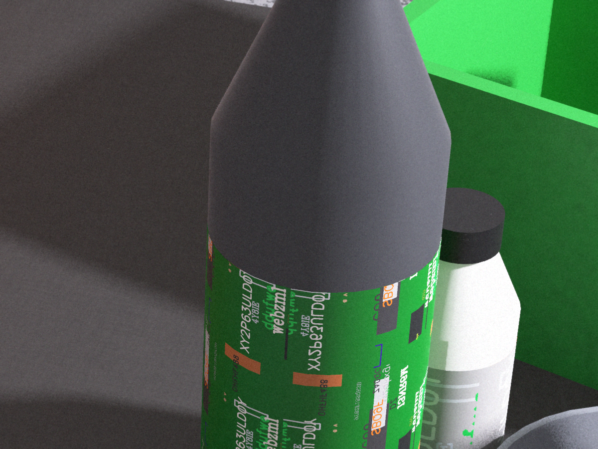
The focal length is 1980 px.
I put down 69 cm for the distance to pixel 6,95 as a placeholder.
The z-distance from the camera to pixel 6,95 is 101.4 cm.
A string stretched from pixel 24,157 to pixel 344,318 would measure 38.1 cm.
